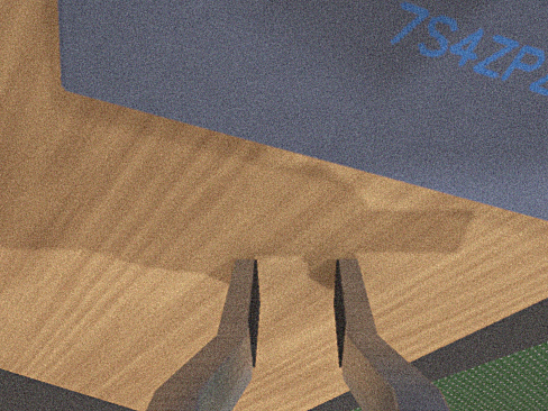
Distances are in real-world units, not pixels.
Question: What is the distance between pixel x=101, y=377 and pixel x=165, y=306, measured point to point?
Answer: 2.7 inches

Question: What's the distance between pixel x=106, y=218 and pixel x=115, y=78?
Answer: 2.2 inches

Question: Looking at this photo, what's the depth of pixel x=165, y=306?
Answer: 6.5 inches

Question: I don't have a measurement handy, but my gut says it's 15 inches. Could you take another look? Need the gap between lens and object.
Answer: 6.5 inches

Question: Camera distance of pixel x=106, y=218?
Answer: 5.4 inches

